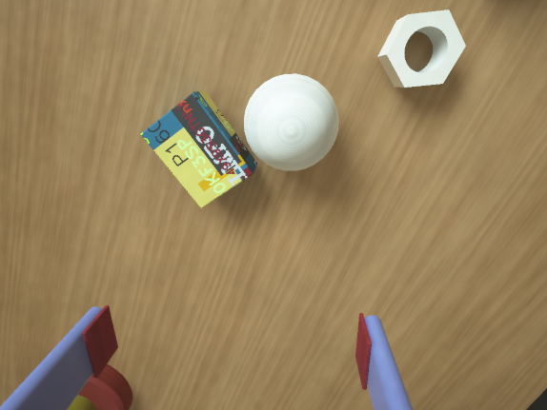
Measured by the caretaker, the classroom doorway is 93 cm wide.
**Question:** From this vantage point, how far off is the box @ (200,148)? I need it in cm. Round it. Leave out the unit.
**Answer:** 20

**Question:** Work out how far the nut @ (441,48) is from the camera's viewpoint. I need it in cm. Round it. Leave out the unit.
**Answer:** 19

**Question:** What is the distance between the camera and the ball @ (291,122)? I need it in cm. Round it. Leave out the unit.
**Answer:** 17

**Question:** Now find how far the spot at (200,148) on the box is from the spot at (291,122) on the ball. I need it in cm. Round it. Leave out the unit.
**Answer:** 6

